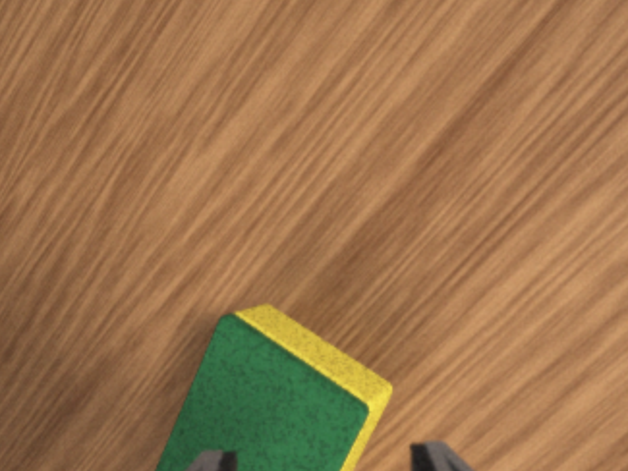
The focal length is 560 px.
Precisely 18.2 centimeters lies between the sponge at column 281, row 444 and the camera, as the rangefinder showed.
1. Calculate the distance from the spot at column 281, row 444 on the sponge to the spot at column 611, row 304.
11.1 centimeters
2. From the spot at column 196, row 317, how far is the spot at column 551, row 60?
16.3 centimeters
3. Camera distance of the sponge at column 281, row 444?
18.2 centimeters
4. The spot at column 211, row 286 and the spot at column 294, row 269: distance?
3.9 centimeters
